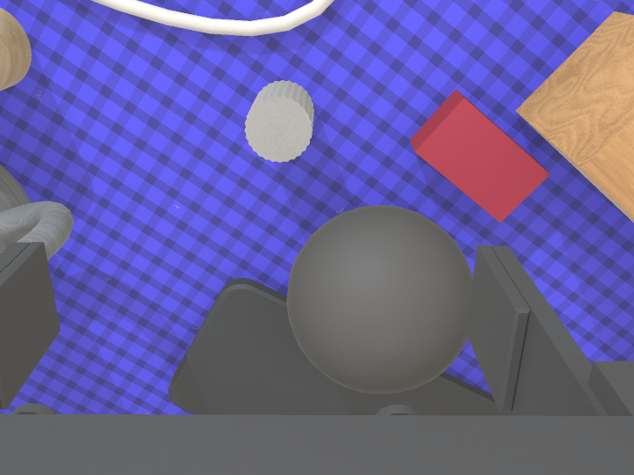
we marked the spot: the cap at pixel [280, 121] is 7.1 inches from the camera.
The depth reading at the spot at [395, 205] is 8.5 inches.
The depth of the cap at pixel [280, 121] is 7.1 inches.
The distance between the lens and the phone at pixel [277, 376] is 9.5 inches.
